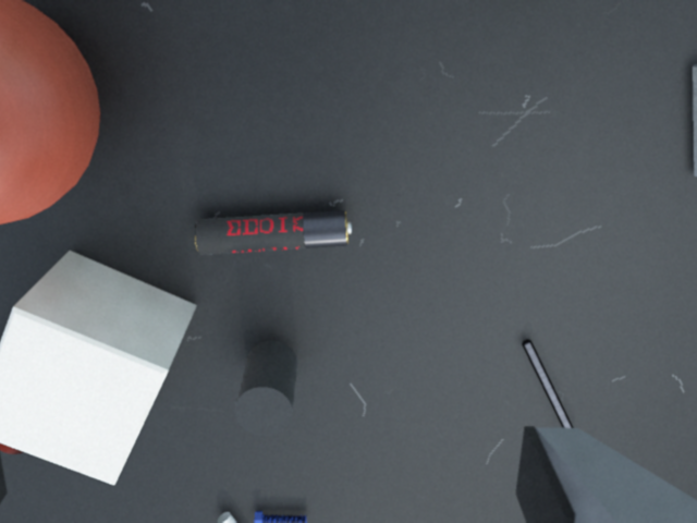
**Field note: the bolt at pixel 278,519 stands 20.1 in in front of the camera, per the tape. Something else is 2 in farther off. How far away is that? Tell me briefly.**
That comes to 22.1 in.

